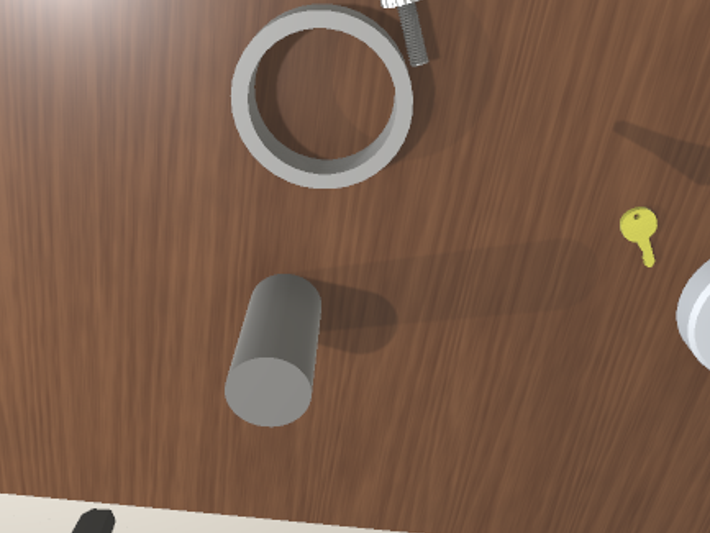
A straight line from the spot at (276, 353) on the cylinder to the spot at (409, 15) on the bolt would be 182 millimetres long.
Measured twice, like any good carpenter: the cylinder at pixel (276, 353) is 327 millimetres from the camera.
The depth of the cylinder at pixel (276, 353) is 327 millimetres.
